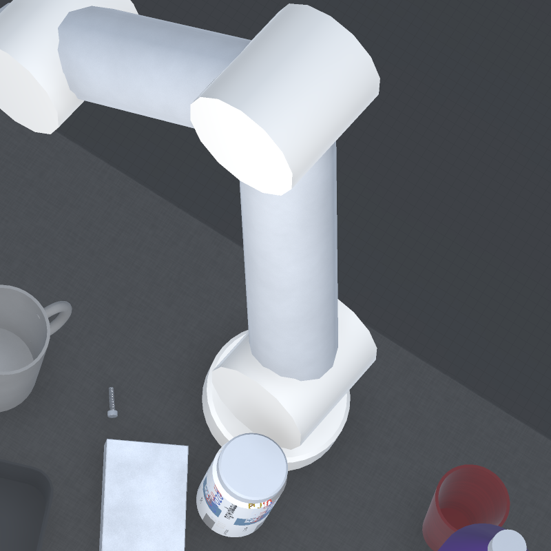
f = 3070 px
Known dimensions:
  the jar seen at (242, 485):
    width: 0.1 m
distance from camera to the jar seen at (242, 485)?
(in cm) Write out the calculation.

Physical size ≈ 10.0 cm, as given
Endpoints: (210, 464), (274, 504)
Size in the image = √((274 - 210)² + (504 - 464)²) = 75 px
Distance = focal length × physical size / size in the image = 3070 × 10.0 / 75 = 409.3 cm
